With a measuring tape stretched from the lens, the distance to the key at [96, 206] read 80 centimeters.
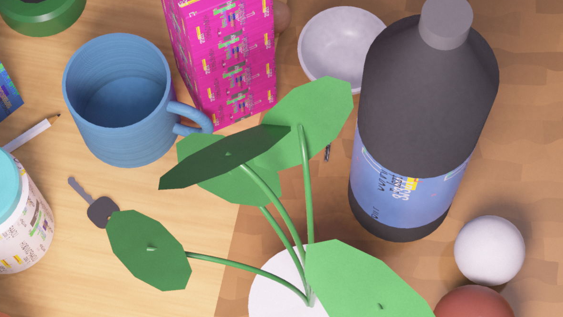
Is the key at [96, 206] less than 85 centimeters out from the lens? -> Yes
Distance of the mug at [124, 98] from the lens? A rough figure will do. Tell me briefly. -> It's 83 centimeters away.
